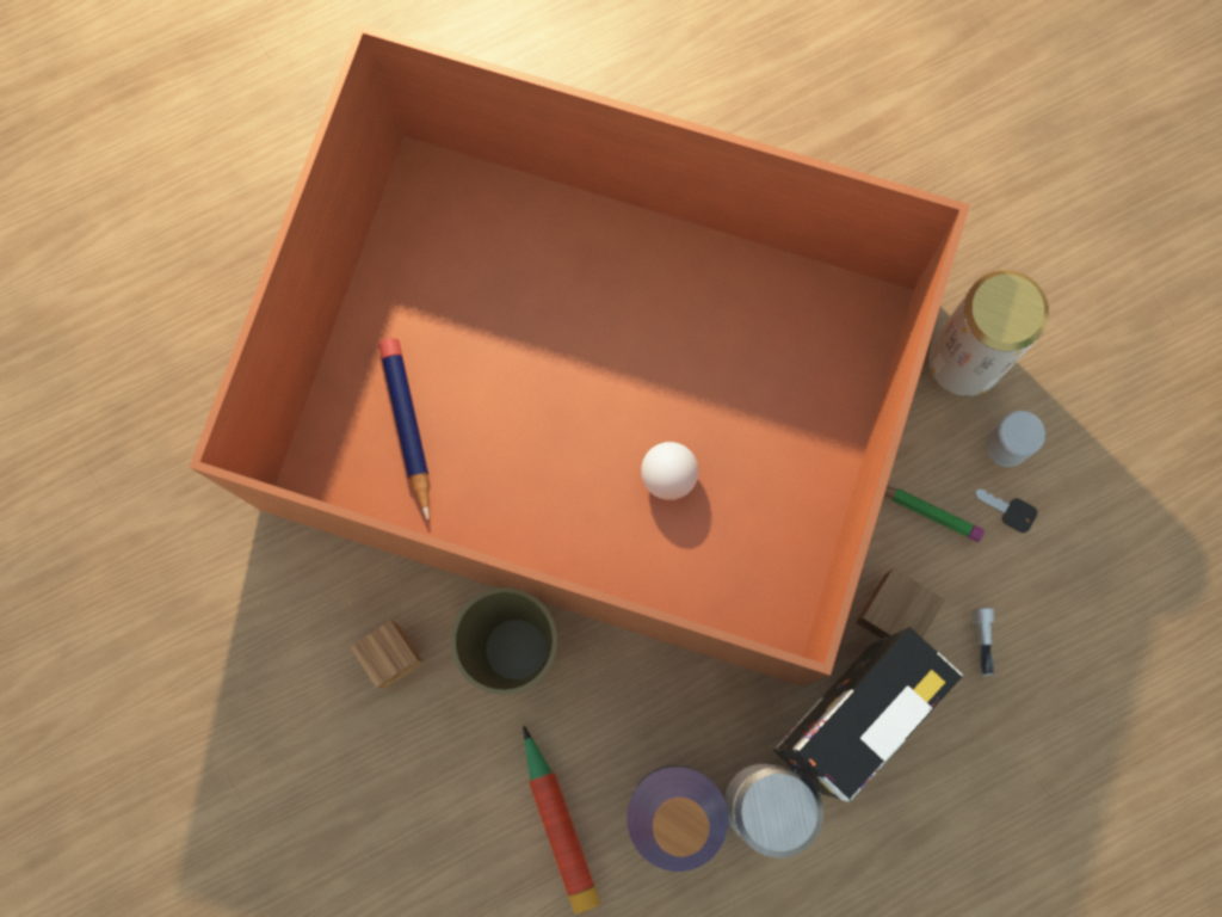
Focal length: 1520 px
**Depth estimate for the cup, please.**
105.6cm.

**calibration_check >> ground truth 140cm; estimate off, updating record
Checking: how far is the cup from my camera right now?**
140cm.

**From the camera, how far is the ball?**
137.4cm.

